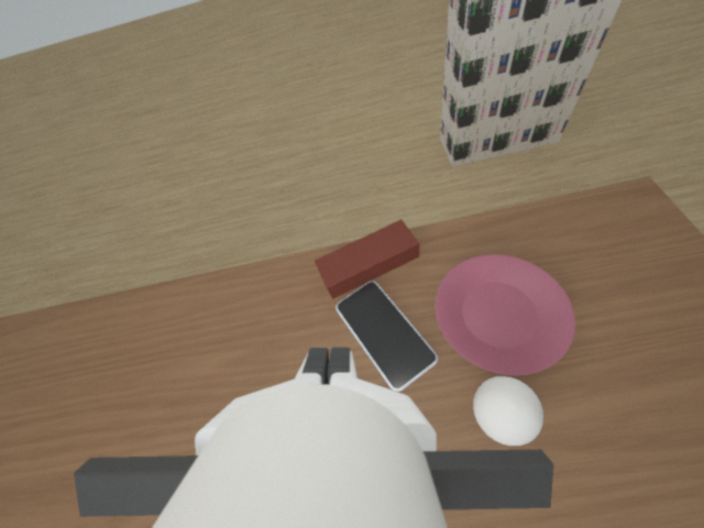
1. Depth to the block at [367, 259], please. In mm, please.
462 mm
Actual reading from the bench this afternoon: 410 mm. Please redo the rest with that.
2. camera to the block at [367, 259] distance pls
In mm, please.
410 mm
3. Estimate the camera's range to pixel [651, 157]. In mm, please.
1298 mm
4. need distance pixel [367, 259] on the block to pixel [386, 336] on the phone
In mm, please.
99 mm
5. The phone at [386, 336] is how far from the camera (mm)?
381 mm
